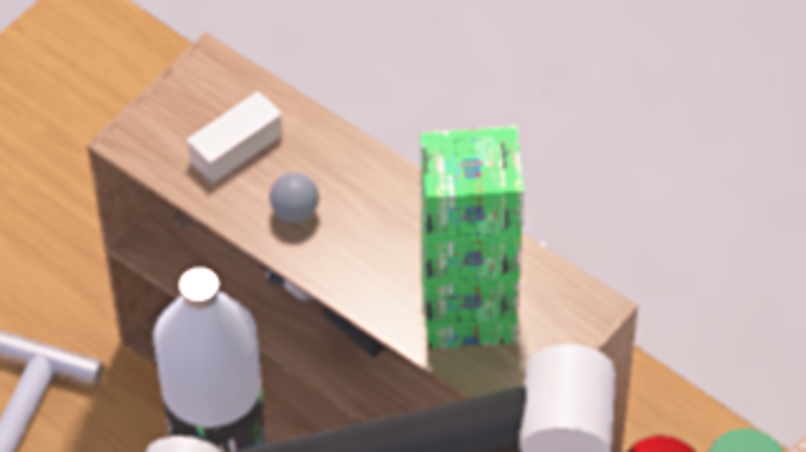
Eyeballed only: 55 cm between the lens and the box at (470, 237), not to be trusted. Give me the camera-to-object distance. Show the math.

True size ≈ 7.7 cm
Edge pixels: (424, 239), (522, 237)
Size in pixels = √((522 - 424)² + (239 - 237)²) = 98 px
Focal length ≈ 2900 px
Depth = focal length × true size / size in pixels = 2900 × 7.7 / 98 = 227.9 cm
